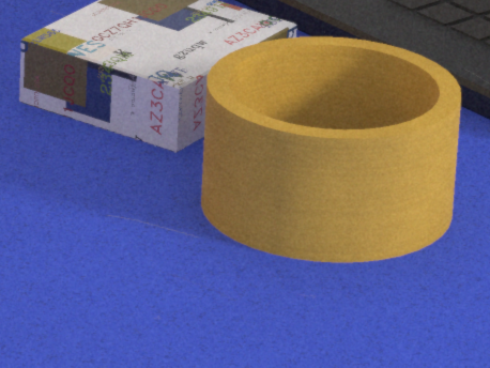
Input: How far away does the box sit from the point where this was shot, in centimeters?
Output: 147
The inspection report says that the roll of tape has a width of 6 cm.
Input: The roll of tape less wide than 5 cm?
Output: nope
